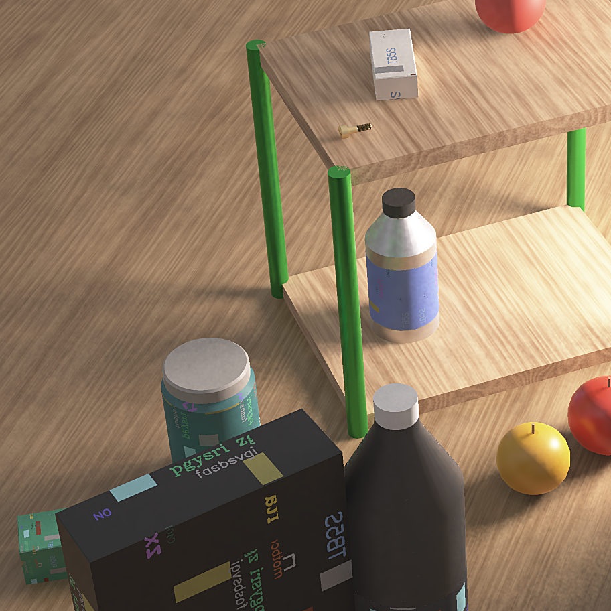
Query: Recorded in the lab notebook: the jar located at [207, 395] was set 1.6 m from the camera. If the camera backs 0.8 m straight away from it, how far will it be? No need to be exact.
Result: That would be 2.4 m.
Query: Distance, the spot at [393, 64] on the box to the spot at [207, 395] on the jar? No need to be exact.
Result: It comes to 0.3 m.
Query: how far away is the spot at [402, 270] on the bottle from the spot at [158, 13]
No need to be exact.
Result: 0.7 m
